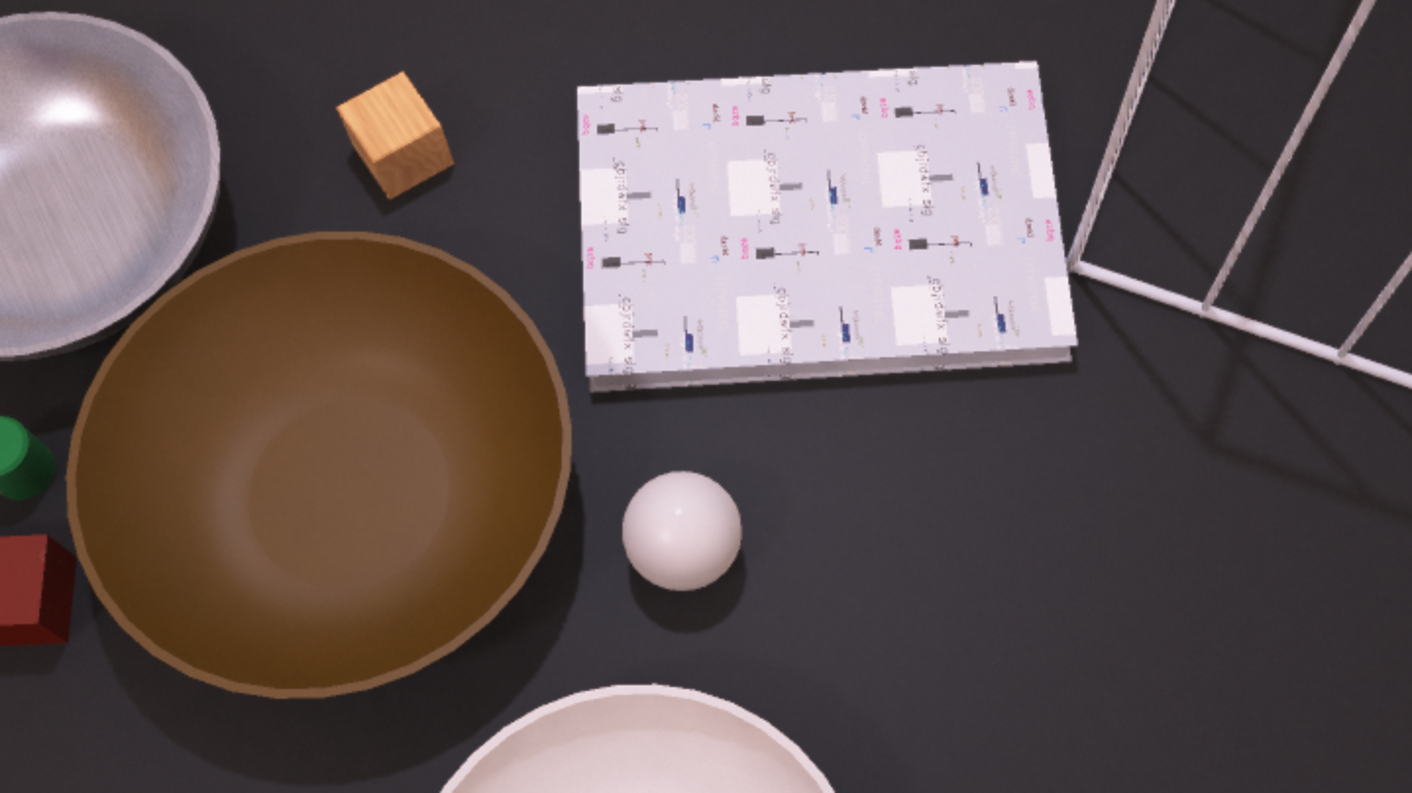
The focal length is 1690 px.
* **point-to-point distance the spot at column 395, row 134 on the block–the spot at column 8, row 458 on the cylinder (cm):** 17.2
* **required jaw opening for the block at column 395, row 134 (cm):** 3
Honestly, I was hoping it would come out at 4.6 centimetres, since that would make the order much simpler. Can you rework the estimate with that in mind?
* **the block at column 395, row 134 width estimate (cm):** 3
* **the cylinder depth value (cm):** 56.4
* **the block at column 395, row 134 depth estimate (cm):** 60.7
